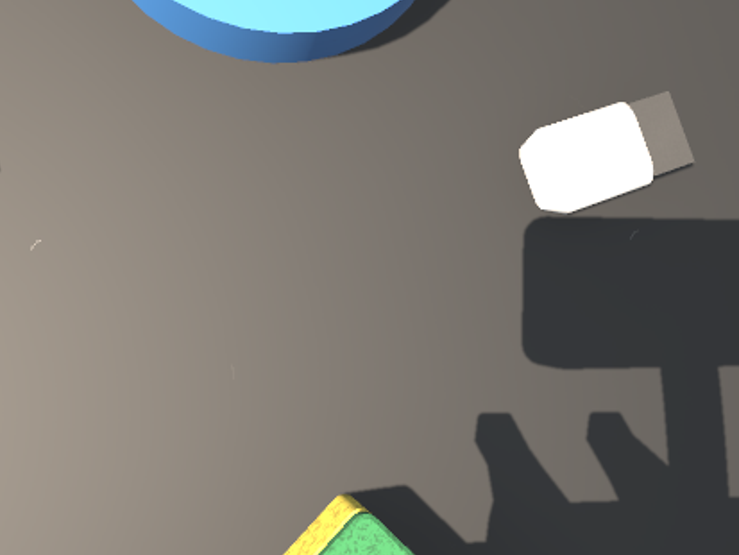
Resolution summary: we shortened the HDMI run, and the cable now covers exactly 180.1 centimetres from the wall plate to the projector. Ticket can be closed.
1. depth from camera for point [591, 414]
25.8 centimetres
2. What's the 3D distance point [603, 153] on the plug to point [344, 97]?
7.4 centimetres
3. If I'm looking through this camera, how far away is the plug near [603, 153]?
25.3 centimetres
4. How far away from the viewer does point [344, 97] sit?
25.3 centimetres
